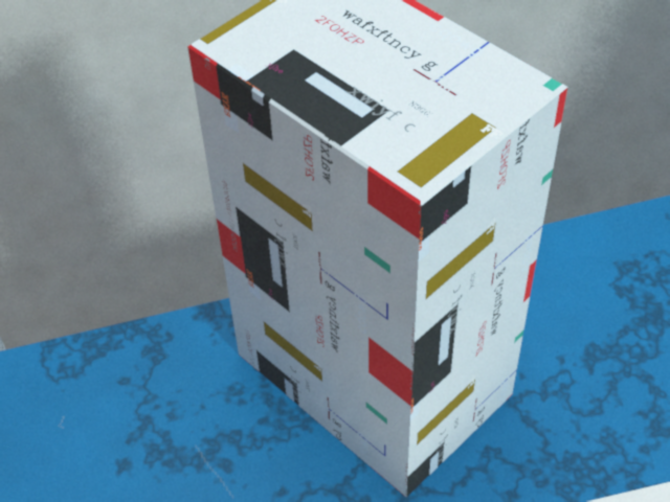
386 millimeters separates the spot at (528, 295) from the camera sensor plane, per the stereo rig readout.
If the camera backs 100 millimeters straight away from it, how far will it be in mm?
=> Going by the figure you gave, it's 486 millimeters.
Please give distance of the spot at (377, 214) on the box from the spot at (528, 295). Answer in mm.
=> It comes to 102 millimeters.
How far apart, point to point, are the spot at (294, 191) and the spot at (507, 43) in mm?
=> I get 474 millimeters.
